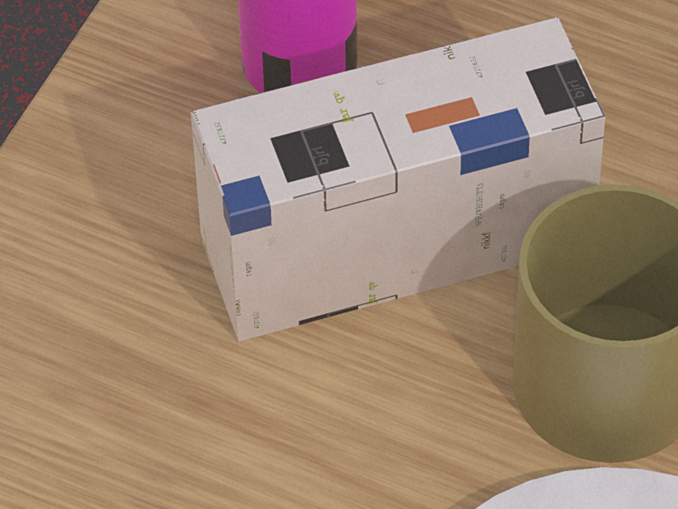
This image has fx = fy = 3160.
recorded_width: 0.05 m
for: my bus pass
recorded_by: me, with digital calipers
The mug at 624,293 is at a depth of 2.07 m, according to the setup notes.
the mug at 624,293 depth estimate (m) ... 2.07
